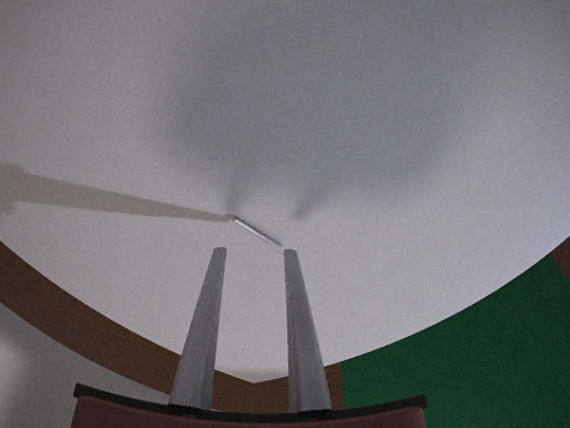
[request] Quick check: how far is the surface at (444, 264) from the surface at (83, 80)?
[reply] Around 25.8 cm
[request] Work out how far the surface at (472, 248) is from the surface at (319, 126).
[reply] Around 15.1 cm
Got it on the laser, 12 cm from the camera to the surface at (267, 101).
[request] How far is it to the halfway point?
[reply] 6 cm
